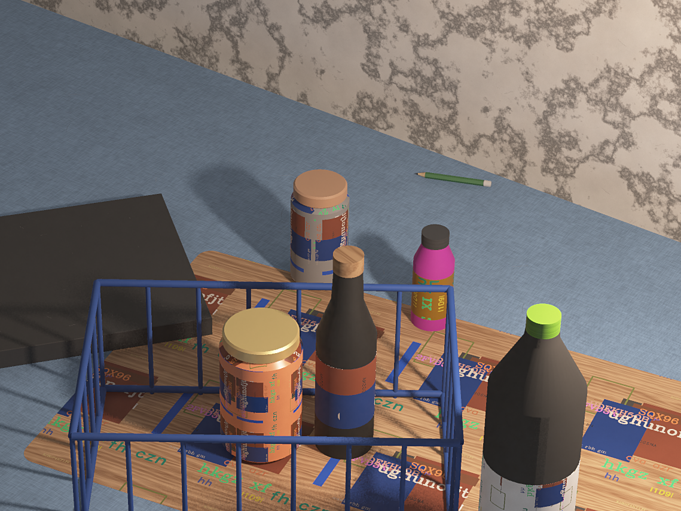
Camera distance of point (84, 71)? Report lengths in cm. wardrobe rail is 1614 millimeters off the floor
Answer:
279
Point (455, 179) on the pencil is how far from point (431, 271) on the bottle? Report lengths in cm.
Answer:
31
